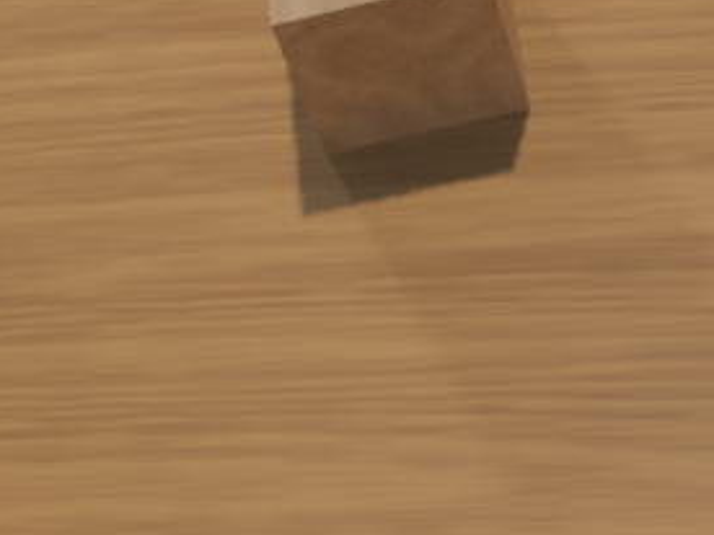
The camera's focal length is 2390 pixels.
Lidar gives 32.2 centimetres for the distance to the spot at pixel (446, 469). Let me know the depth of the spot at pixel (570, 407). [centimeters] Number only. 32.3
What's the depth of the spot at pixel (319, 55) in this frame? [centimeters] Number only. 33.8
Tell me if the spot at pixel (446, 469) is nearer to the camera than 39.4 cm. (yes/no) yes
